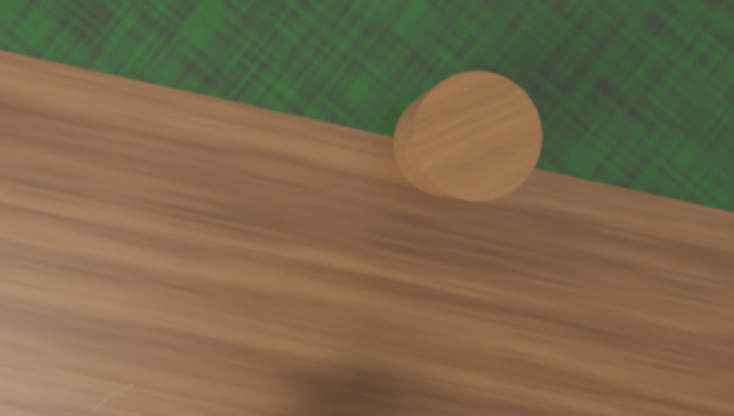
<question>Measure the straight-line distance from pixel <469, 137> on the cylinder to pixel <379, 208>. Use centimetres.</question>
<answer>About 4.2 centimeters.</answer>
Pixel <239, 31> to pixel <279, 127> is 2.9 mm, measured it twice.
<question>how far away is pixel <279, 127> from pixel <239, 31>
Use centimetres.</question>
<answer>I think there's been a mix-up: it looks like 2.9 centimeters, not 2.9 mm.</answer>
